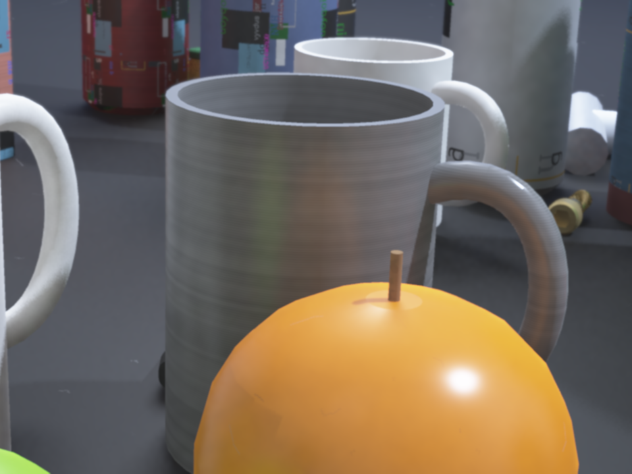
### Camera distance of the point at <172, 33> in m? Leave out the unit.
0.755

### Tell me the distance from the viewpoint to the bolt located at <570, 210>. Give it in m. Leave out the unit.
0.544

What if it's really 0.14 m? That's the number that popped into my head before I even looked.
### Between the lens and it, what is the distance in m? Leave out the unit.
0.544

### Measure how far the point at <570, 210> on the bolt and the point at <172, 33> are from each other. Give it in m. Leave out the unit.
0.315

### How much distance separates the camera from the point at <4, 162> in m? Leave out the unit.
0.636

